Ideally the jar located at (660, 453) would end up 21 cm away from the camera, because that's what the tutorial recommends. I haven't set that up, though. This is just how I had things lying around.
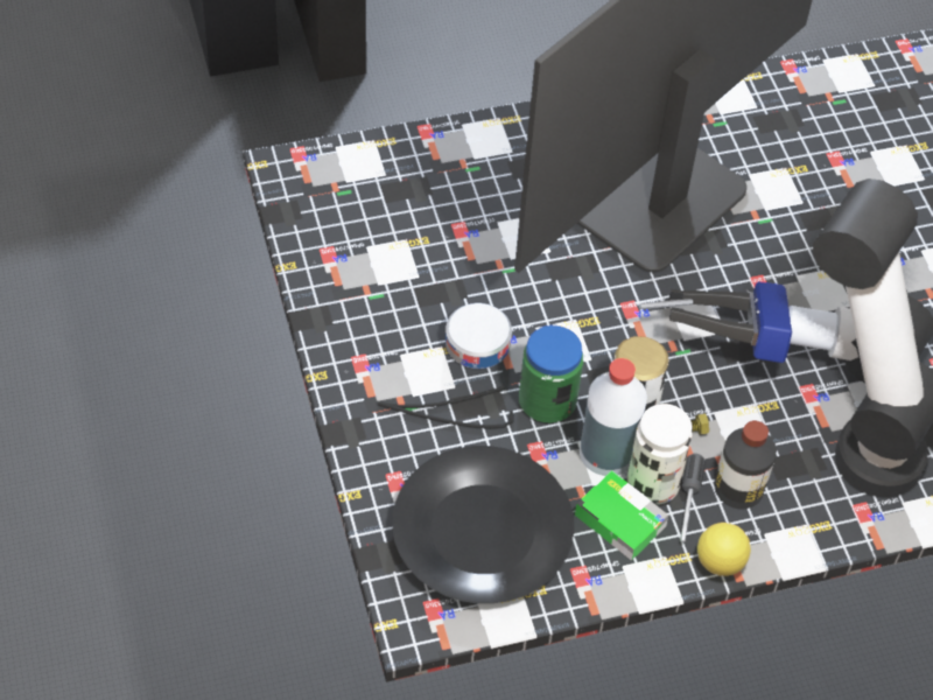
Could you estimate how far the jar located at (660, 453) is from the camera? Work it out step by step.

Actual span ≈ 6.2 cm
Endpoints: (634, 448), (685, 459)
Apparent span = √((685 − 634)² + (459 − 448)²) = 52 px
Focal length ≈ 1940 px
Distance from the camera = focal length × actual span ÷ apparent span = 1940 × 6.2 ÷ 52 = 231.3 cm
